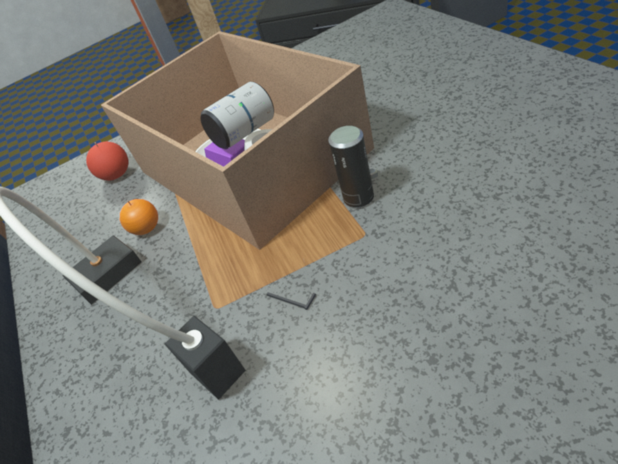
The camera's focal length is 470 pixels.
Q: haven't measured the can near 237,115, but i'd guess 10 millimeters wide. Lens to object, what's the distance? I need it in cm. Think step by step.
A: Real size ≈ 7.1 cm
Opposite edges: (225, 96), (250, 133)
Apparent size = √((250 - 225)² + (133 - 96)²) = 45 px
Depth = focal length · real size / apparent size = 470 · 7.1 / 45 = 74.2 cm
